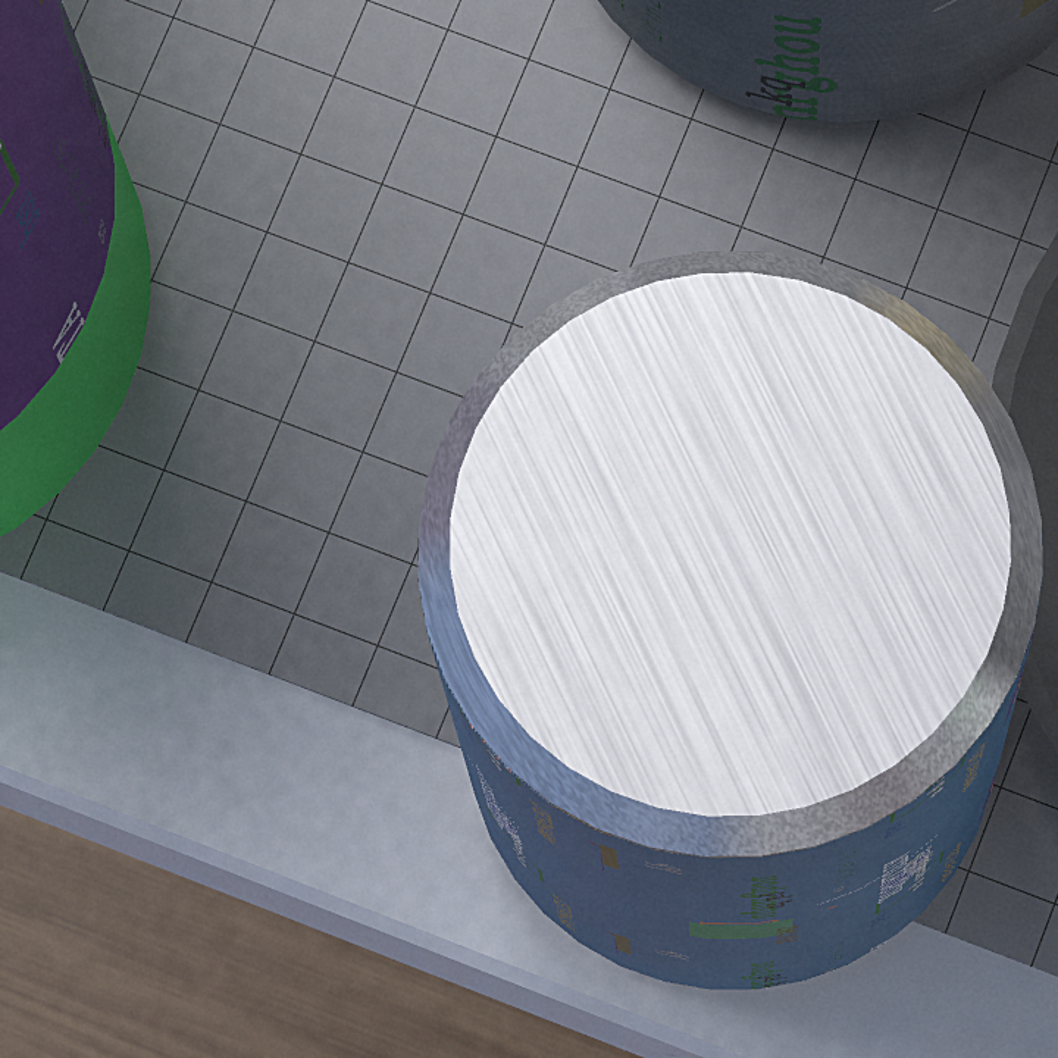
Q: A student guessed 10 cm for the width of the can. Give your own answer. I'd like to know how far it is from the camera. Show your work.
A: Real span ≈ 7.3 cm
Edge pixels: (449, 702), (1041, 528)
Apparent span = √((1041 - 449)² + (702 - 528)²) = 617 px
Focal length ≈ 4660 px
Distance from the camera = focal length · real span / apparent span = 4660 · 7.3 / 617 = 55.1 cm
